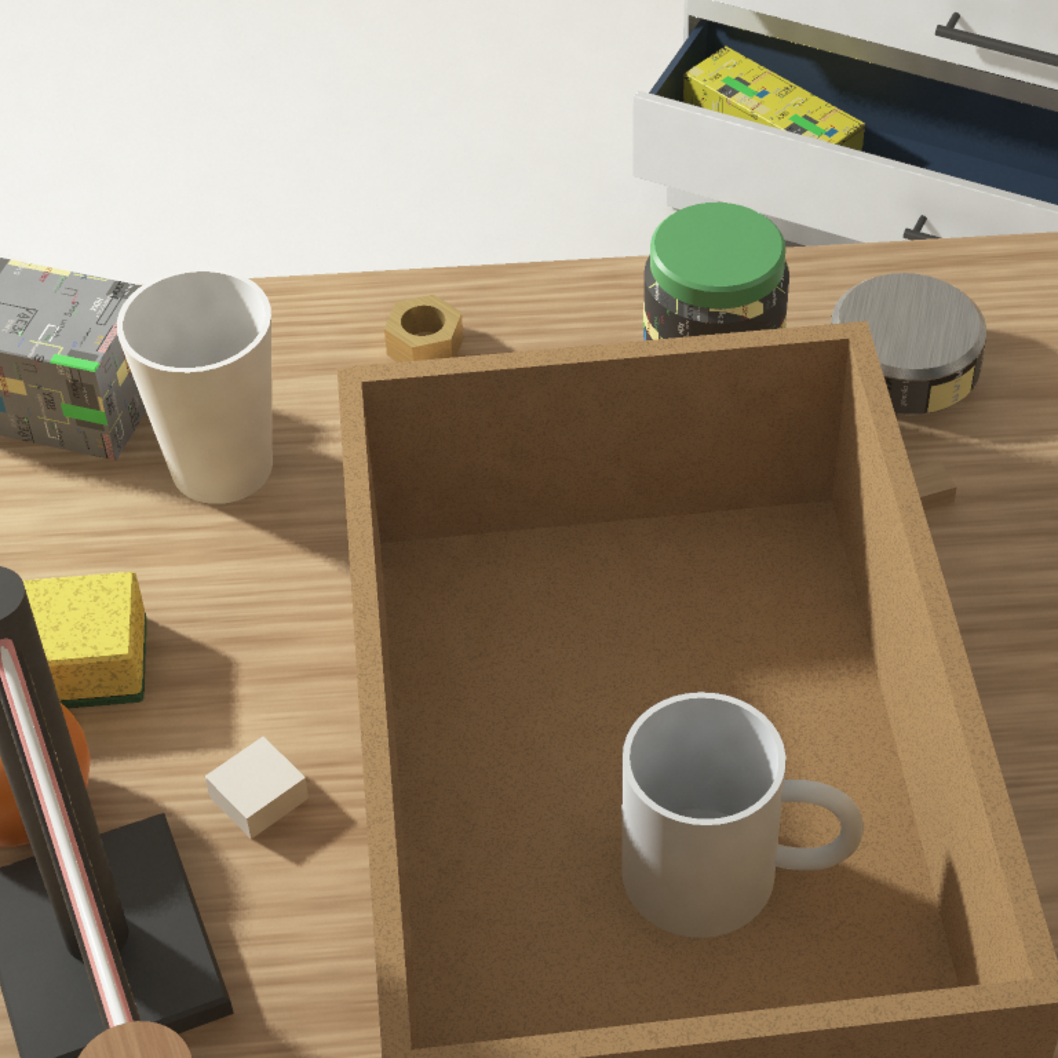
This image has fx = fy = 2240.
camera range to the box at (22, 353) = 1159 millimeters
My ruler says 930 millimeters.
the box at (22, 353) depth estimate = 930 millimeters
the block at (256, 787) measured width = 30 millimeters
